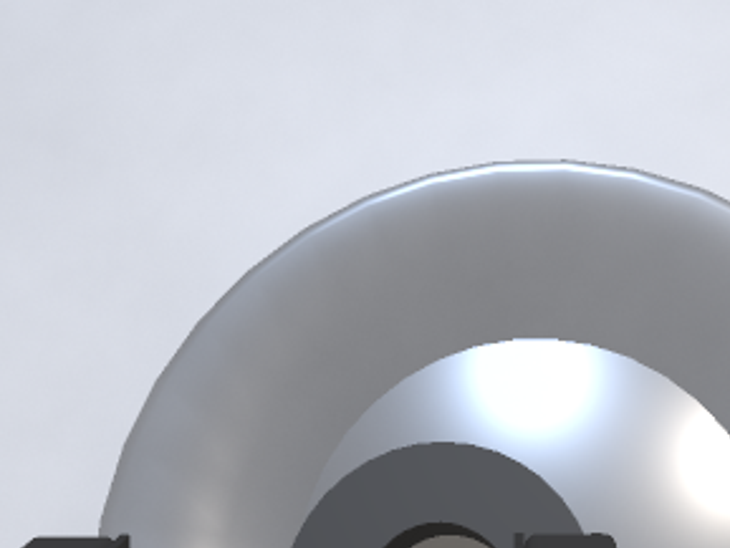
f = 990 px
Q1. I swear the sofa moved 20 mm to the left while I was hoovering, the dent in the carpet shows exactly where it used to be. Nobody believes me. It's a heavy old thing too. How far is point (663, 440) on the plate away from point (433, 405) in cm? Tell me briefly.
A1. 5.6 cm or so.

